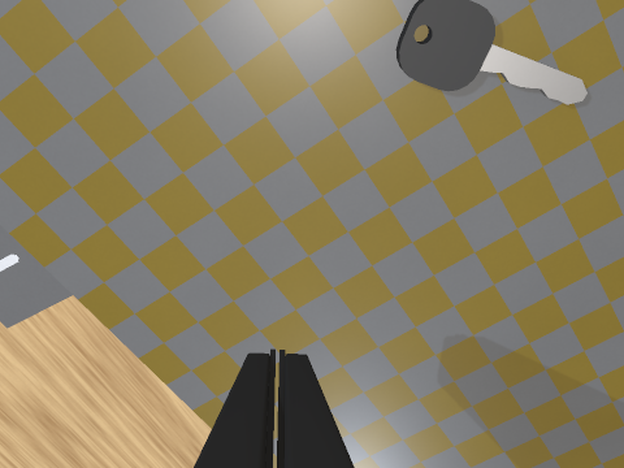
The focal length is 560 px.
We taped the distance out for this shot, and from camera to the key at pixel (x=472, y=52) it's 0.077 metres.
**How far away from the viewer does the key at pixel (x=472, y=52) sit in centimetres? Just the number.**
7.7

